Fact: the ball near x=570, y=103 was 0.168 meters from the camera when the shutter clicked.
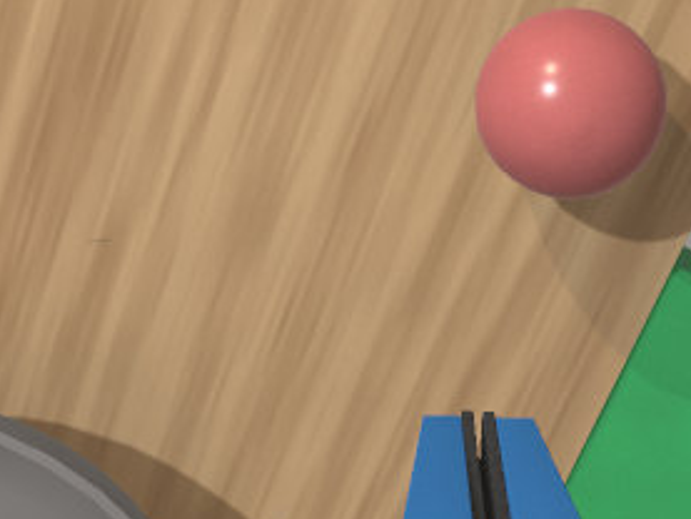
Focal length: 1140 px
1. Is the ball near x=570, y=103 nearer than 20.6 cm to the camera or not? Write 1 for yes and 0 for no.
1
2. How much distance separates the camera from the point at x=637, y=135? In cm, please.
It's 17.2 cm away.
